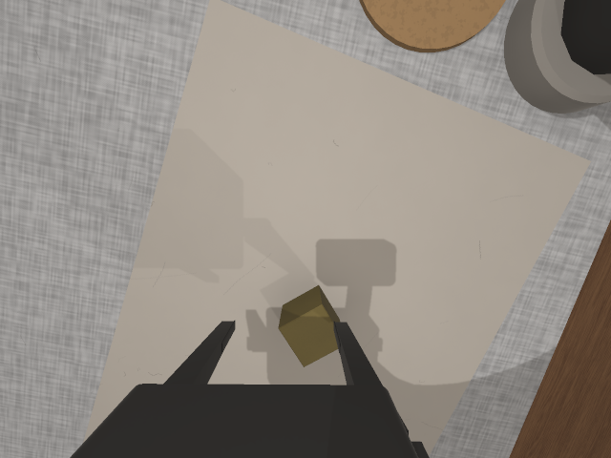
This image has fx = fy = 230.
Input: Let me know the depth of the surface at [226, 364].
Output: Maybe 183 millimetres.
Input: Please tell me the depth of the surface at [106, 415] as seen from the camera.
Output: Estimated at 189 millimetres.
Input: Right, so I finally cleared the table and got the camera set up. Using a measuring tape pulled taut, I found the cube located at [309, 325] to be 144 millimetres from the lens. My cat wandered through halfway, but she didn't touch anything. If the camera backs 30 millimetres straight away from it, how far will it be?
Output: Going by the figure you gave, it's 174 millimetres.
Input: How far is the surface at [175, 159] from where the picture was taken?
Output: The camera is 159 millimetres from the surface at [175, 159].
